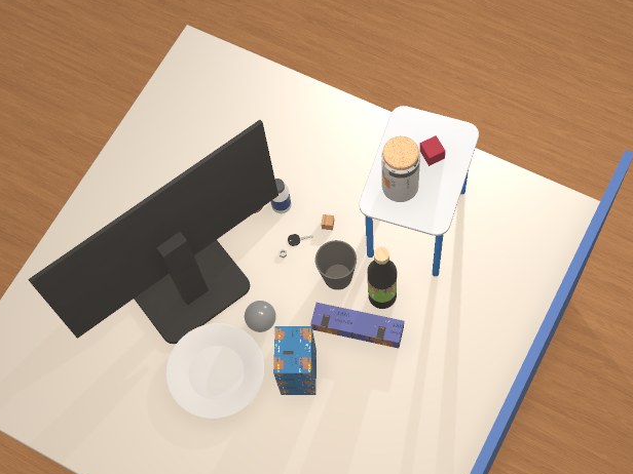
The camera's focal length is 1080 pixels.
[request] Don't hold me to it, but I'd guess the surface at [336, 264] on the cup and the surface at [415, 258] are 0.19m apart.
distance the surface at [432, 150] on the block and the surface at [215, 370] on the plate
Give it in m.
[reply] ~0.64m
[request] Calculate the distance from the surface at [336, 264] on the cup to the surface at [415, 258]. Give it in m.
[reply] Just about 0.17m.
